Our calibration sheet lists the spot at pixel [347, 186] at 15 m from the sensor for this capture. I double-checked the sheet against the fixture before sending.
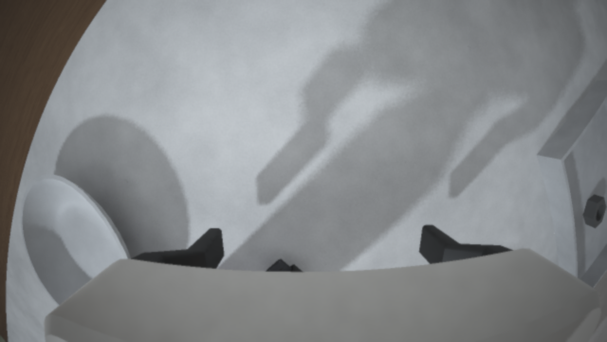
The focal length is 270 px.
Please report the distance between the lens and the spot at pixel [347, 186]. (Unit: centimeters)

I think there's been a mix-up: it looks like 14.7 centimetres, not 15 m.

